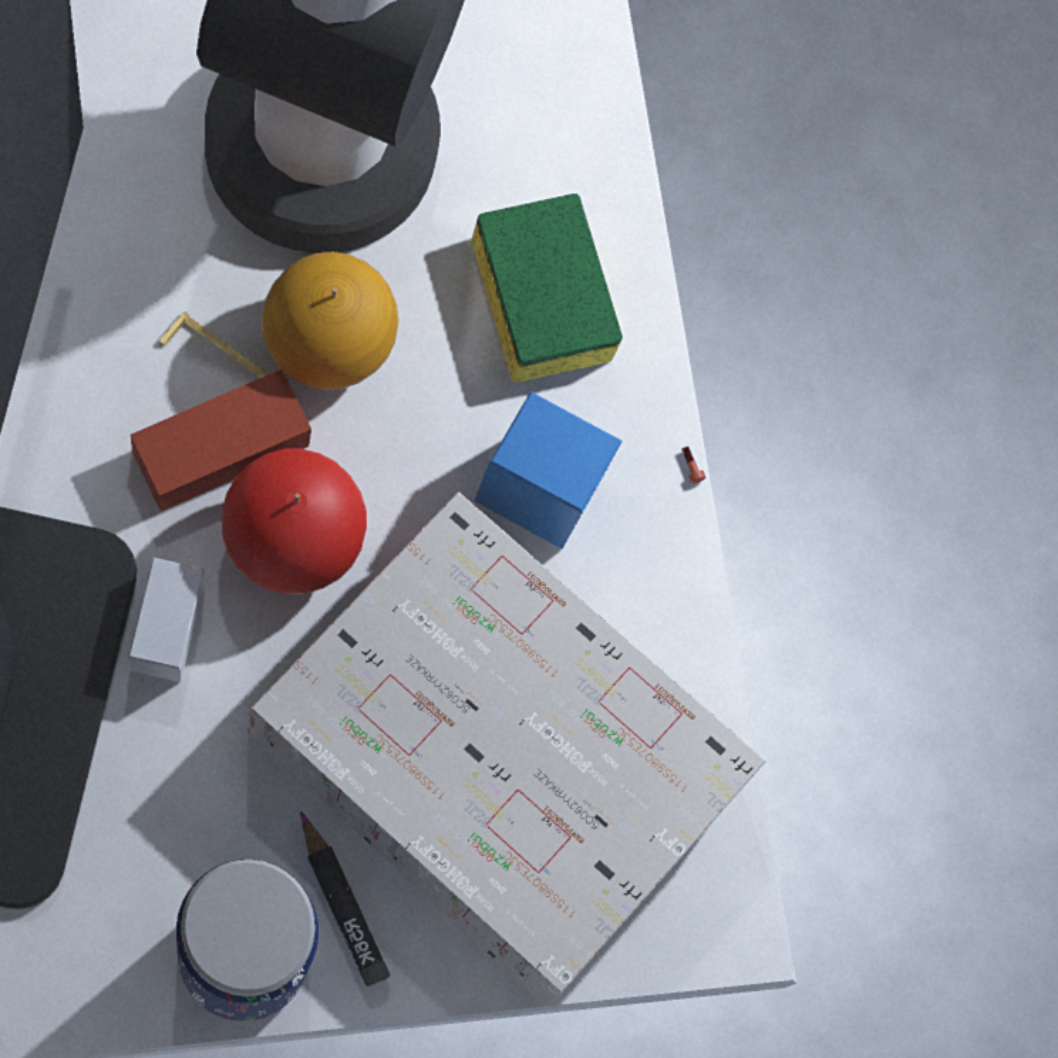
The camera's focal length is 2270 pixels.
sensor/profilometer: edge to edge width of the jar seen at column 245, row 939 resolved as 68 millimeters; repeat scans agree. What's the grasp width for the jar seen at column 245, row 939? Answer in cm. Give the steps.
Actual size ≈ 6.8 cm (your figure)
There's nothing to calculate: the width is 6.8 cm.
